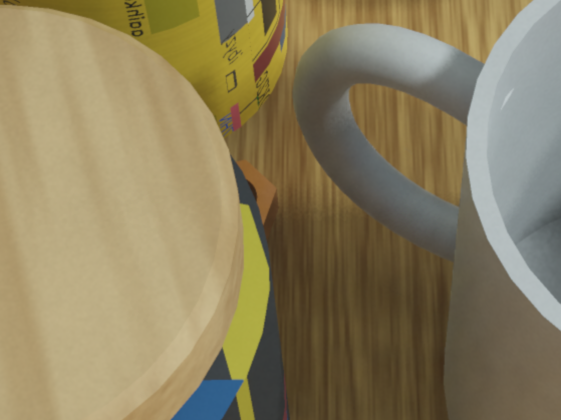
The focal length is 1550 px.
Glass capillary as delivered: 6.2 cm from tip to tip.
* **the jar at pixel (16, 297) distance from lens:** 19.8 cm.
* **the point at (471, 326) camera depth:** 24.6 cm.
